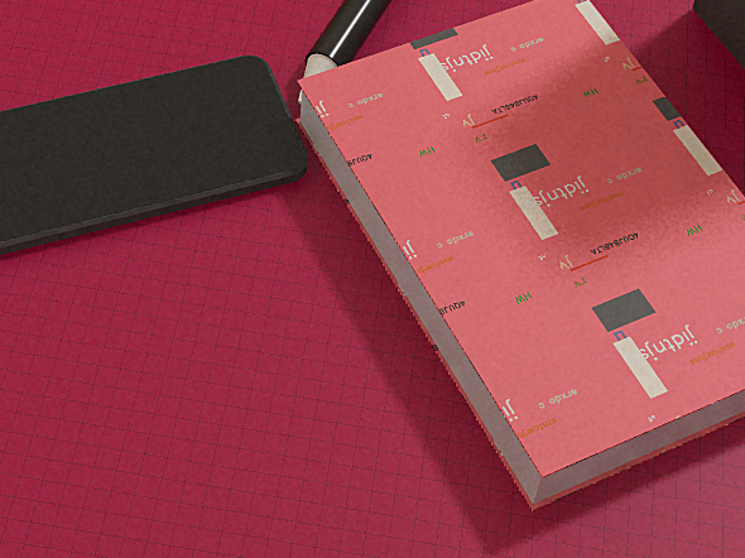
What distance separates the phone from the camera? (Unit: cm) Roughly 72.7 cm.
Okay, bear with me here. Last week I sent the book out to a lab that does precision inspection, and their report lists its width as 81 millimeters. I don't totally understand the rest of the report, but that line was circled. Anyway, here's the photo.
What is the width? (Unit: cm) 8.1 cm.
